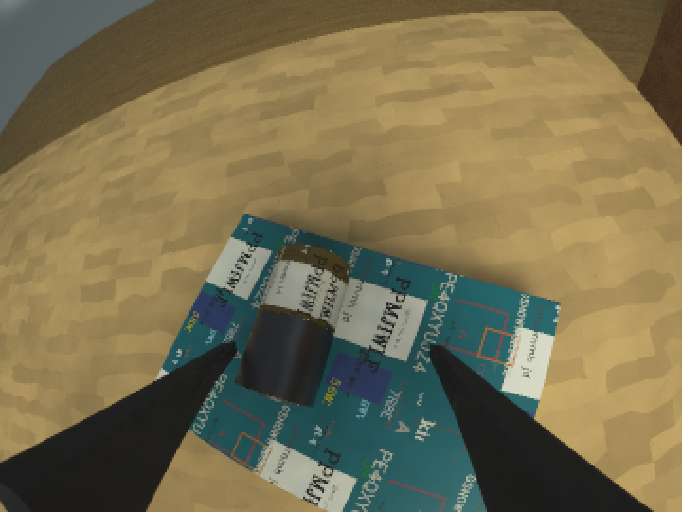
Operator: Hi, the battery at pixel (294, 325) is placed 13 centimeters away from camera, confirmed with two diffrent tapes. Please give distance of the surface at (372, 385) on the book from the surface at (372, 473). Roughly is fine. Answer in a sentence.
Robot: It comes to 4 centimeters.
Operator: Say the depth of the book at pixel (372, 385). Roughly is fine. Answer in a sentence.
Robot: The depth is 14 centimeters.
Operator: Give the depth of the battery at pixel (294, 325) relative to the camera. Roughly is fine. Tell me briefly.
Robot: 13 centimeters, as you mentioned.
